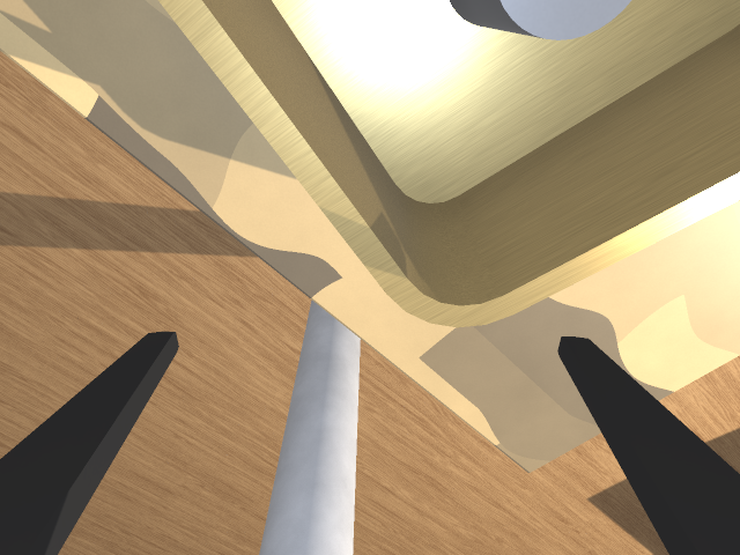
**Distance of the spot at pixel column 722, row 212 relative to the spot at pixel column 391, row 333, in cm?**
About 15.9 cm

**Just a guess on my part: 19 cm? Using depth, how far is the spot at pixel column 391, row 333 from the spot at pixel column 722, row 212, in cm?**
About 15.9 cm

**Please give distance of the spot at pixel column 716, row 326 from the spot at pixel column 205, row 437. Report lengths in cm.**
About 138.3 cm

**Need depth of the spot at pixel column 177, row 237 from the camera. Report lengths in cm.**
About 105.6 cm

